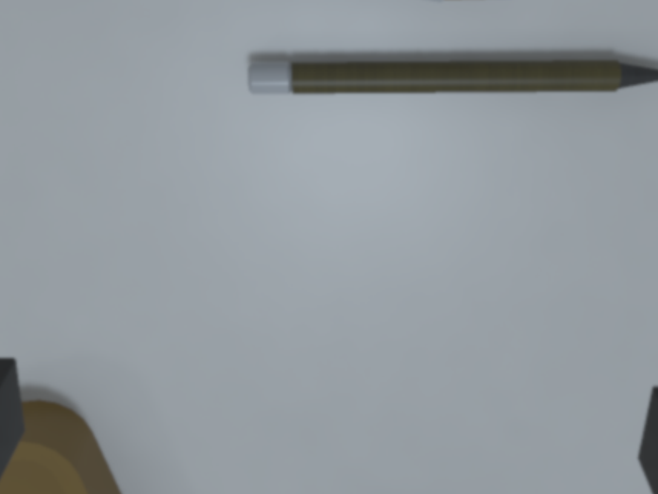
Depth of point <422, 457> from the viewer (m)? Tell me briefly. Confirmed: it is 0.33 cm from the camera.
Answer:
About 0.327 metres, going by the photo. Is 0.33 cm a typo?
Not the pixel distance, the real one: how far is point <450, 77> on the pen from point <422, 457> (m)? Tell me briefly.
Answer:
Around 0.137 metres, point to point.
